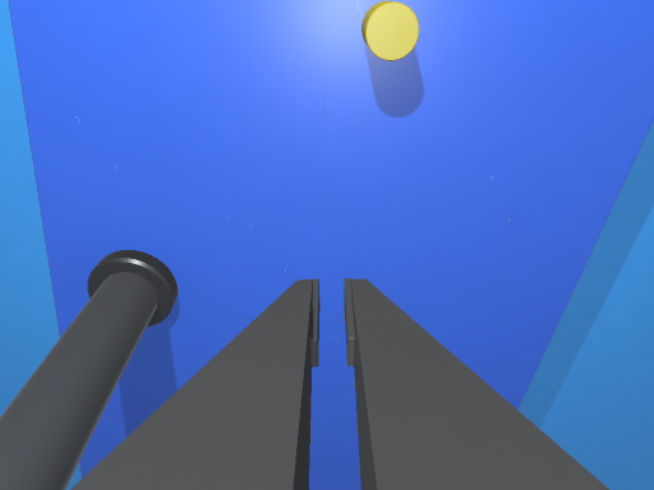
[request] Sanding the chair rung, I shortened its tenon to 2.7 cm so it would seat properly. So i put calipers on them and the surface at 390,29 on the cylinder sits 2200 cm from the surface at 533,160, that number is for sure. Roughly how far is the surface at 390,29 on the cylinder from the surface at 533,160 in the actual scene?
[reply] Roughly 19.6 cm. The 2200 cm figure must have the wrong number or unit.
